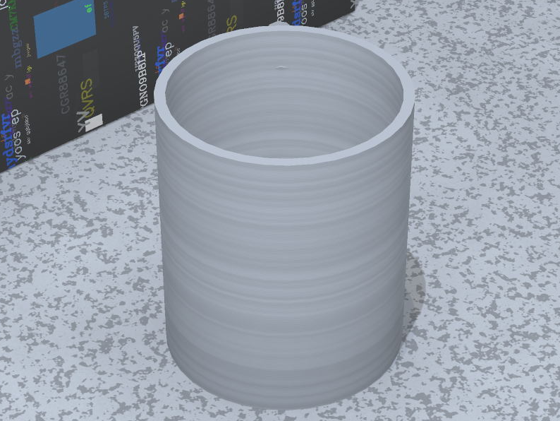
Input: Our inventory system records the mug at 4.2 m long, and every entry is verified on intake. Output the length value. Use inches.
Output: About 4.2 in, going by the photo. Is 4.2 m a typo?
